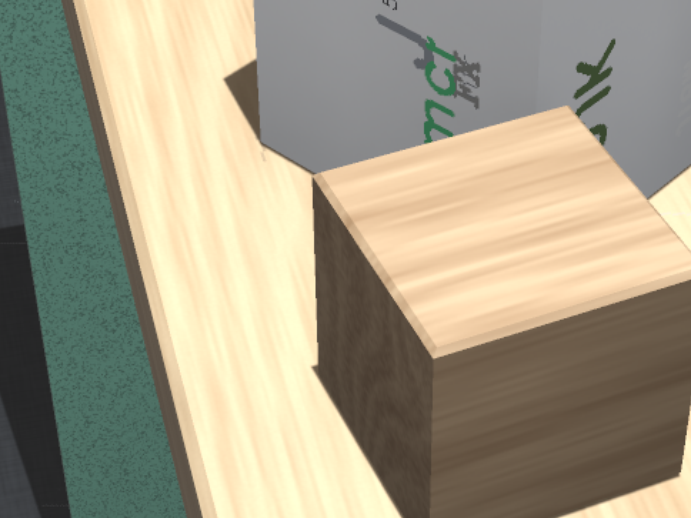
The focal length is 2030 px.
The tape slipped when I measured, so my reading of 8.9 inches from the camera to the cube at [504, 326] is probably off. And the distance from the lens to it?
About 10.9 inches.
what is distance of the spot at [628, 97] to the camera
About 13.4 inches.
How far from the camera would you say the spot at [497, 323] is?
About 10.9 inches.
